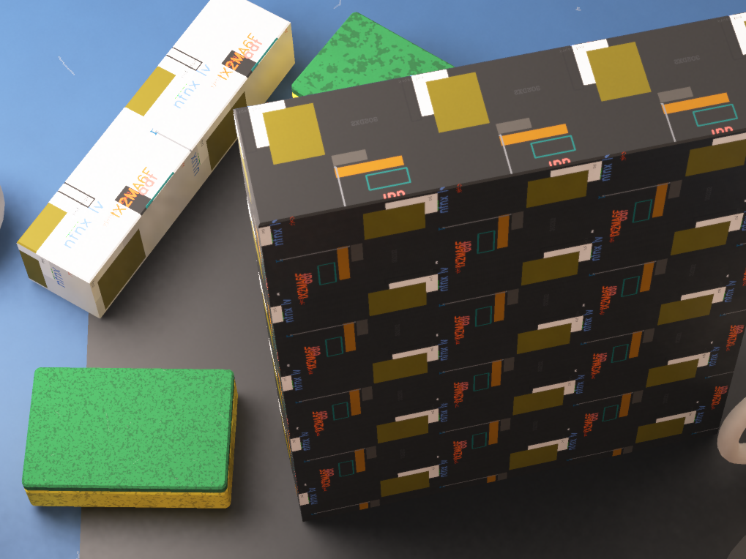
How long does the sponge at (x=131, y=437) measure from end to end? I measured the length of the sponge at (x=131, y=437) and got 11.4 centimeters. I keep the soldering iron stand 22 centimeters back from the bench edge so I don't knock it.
11.4 centimeters
